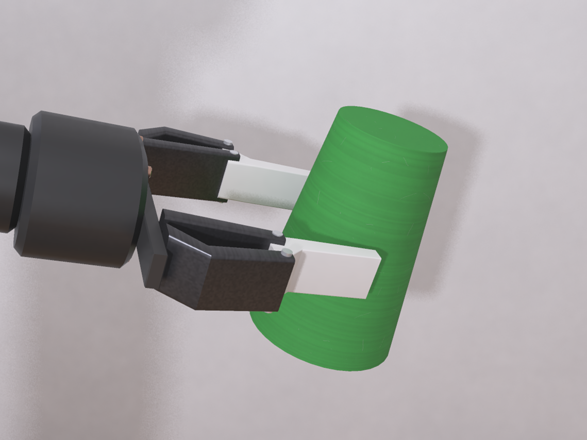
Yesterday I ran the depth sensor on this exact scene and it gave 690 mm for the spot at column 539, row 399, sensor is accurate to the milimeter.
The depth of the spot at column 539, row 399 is 690 mm.
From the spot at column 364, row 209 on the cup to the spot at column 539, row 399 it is 429 mm.
